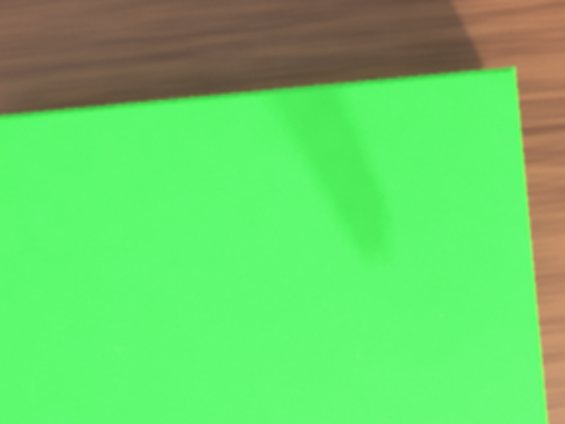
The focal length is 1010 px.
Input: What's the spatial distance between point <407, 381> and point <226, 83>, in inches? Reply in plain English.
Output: The distance is about 2.5in.
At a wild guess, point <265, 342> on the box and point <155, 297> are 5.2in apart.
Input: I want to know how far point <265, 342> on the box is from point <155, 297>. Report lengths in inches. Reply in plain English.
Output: Just about 0.8in.
